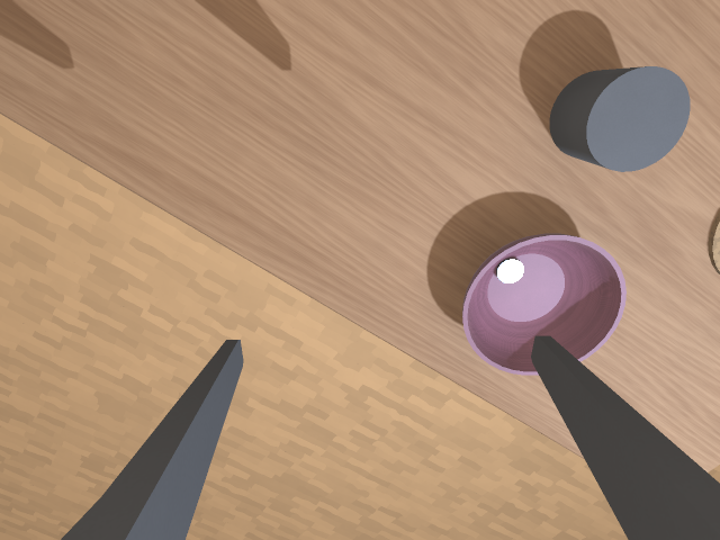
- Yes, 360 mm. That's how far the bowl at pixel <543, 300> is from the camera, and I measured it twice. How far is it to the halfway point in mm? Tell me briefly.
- It works out to 180 mm.
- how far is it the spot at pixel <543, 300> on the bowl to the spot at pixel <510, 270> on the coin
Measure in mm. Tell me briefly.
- Straight line: 48 mm.
